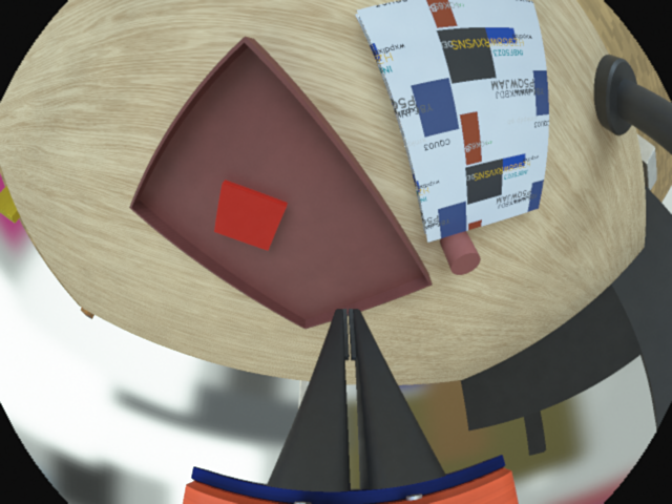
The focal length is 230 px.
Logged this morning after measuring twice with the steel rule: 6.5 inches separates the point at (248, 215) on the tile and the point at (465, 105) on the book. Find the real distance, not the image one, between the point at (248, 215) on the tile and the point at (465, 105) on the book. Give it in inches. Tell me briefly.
6.5 inches
